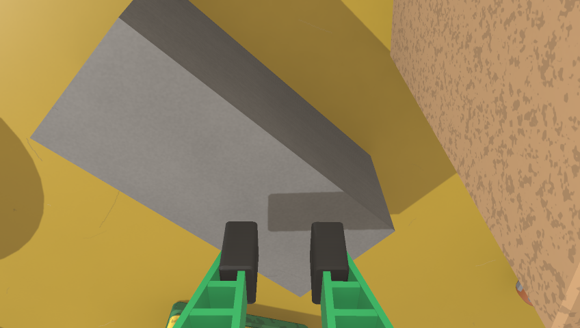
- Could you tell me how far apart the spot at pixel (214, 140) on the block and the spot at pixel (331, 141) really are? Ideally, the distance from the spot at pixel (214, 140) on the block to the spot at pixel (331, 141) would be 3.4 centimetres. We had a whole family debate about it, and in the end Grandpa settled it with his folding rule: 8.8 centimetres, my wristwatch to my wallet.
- 4.3 centimetres.
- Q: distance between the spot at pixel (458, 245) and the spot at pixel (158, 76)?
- 14.4 centimetres.
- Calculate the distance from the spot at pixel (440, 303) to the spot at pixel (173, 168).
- 15.3 centimetres.
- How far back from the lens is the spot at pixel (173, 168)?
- 11.4 centimetres.
